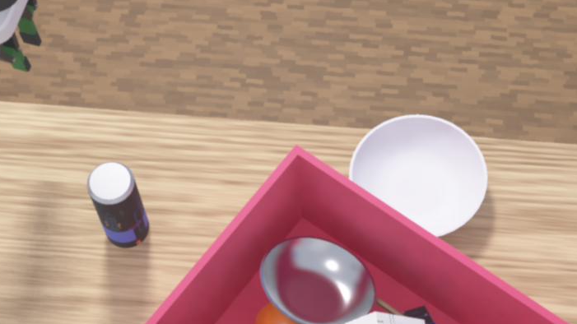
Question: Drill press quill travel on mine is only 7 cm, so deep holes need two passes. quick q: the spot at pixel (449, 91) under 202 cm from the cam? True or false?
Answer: False.

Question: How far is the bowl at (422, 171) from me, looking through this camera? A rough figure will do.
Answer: About 159 cm.

